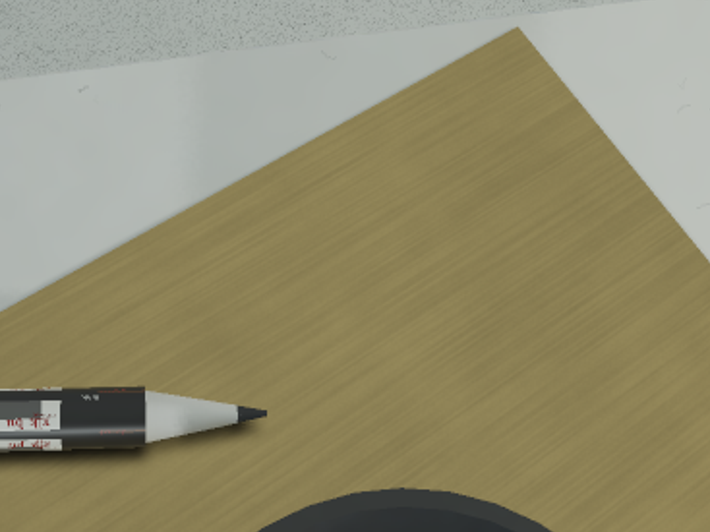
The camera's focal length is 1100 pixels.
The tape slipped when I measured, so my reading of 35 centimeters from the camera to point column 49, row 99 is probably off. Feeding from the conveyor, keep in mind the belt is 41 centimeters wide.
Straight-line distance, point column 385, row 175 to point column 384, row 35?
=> 4.9 centimeters.
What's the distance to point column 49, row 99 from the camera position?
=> 31.7 centimeters.
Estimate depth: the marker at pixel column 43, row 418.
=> 26.5 centimeters.
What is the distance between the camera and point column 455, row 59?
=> 34.8 centimeters.
